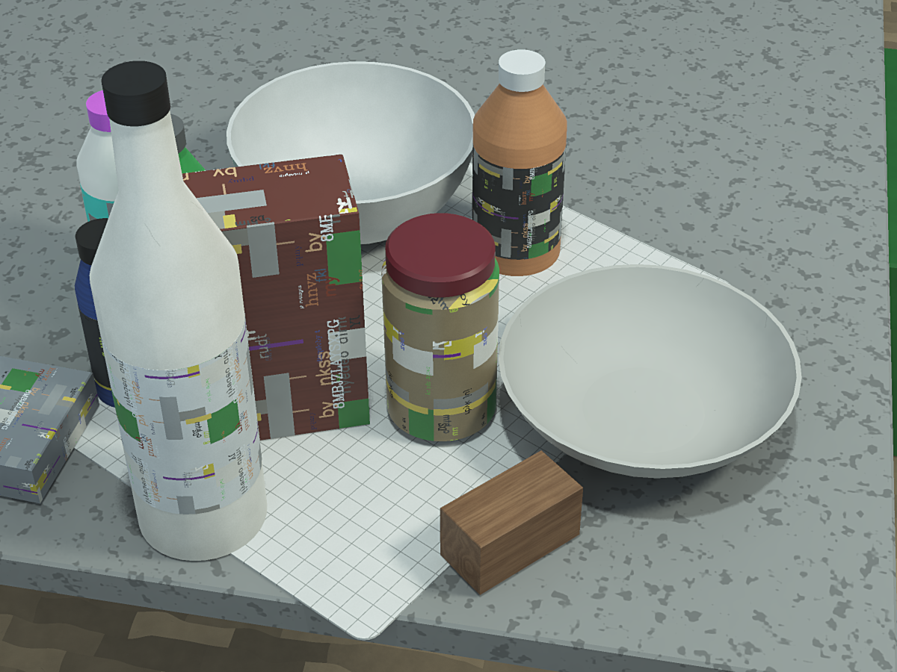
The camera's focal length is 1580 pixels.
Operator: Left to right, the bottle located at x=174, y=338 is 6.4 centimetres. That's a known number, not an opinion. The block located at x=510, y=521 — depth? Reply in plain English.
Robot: 75.7 centimetres.
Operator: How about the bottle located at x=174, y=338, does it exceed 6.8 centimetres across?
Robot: Nope.
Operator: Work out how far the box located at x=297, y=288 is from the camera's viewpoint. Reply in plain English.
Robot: The depth is 78.3 centimetres.
